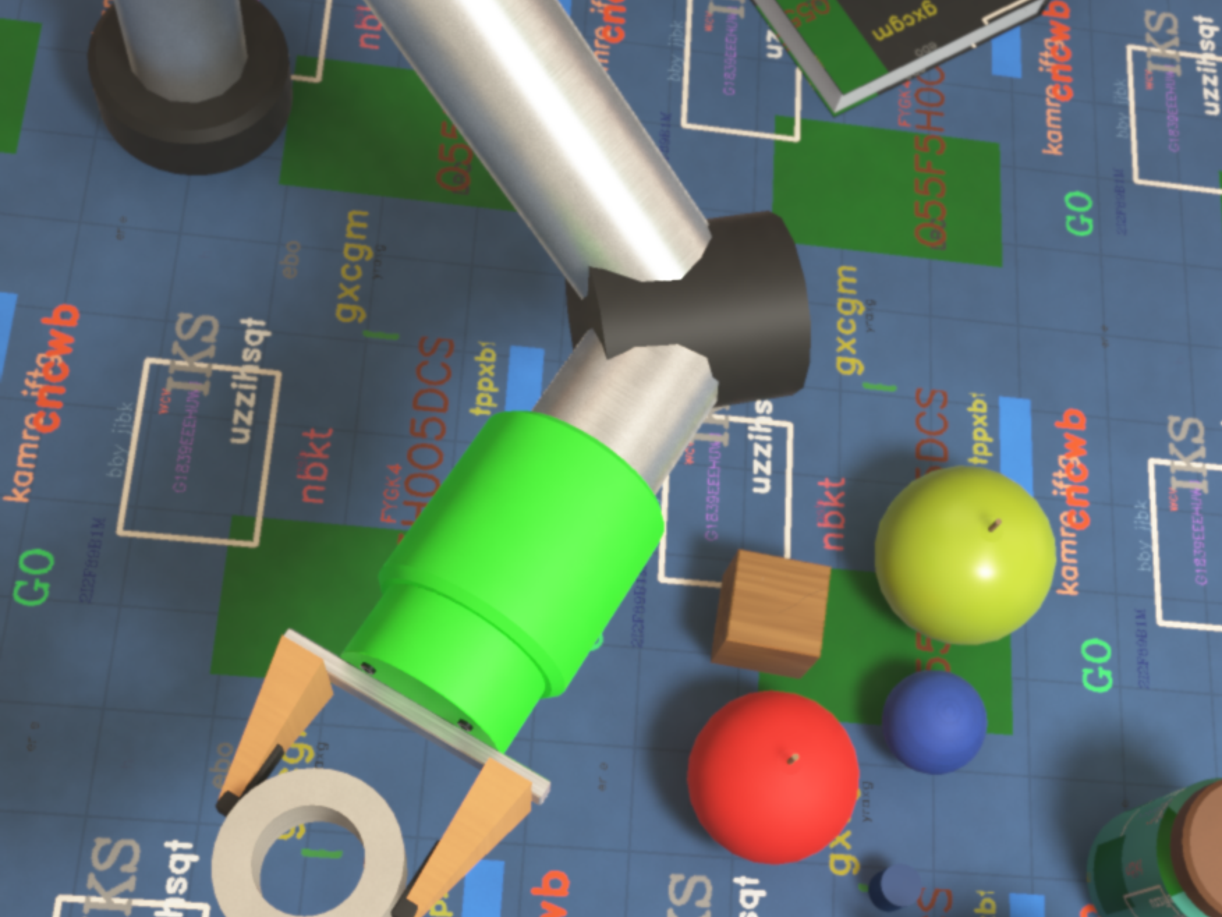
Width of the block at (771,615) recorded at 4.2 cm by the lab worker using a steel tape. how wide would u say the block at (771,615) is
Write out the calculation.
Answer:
Physical span ≈ 4.2 cm (given)
So the width is 4.2 cm.
